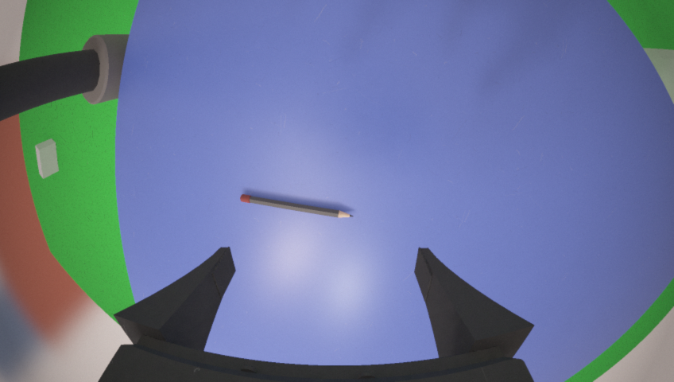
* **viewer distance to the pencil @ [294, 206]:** 23.2cm.
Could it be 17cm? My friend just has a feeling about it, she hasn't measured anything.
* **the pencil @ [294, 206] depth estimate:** 23.2cm.
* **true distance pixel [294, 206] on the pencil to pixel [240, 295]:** 17.6cm.
